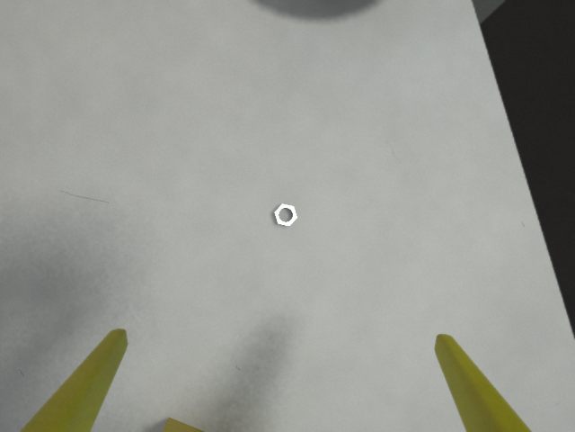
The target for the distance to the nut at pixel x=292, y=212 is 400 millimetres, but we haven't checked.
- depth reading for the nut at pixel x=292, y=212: 217 millimetres
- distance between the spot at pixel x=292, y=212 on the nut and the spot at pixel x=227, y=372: 80 millimetres
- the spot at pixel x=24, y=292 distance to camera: 205 millimetres
